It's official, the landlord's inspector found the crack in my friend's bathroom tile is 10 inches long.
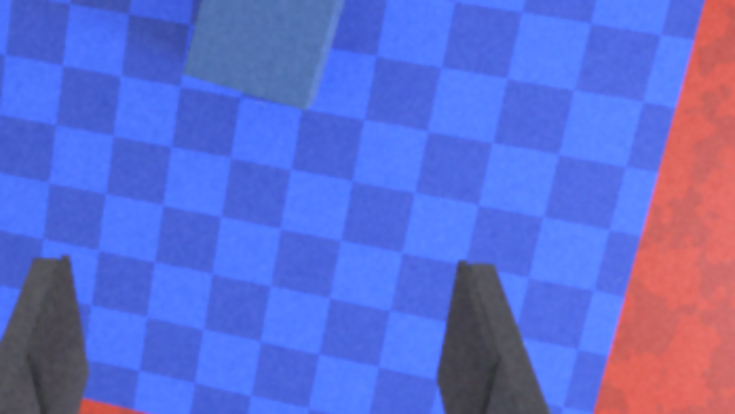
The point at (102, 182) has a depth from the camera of 10 inches.
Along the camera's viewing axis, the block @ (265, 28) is 8 inches out.
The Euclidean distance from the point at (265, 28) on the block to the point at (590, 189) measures 5 inches.
